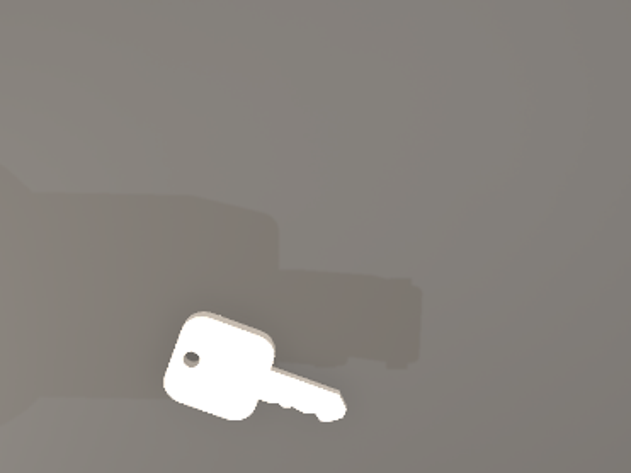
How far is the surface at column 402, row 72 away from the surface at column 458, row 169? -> 2.5 cm
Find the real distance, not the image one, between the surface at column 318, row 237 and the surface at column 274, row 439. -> 5.2 cm
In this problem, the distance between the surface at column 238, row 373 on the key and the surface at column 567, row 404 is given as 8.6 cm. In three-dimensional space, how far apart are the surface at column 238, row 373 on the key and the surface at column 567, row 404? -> 8.6 cm
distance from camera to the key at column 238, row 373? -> 22.6 cm
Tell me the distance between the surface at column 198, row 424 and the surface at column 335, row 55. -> 10.2 cm
